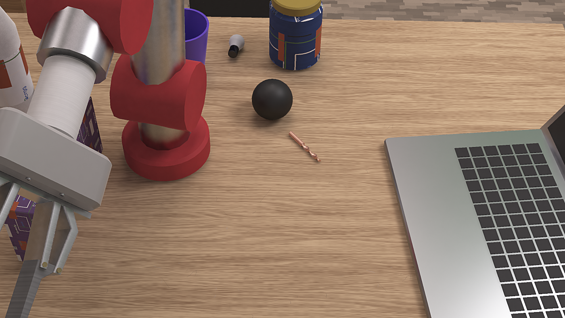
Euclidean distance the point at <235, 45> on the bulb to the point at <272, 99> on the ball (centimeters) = 15.8
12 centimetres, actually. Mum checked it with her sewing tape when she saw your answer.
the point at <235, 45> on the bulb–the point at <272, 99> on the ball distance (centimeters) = 12
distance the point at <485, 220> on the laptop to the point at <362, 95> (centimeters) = 20.1
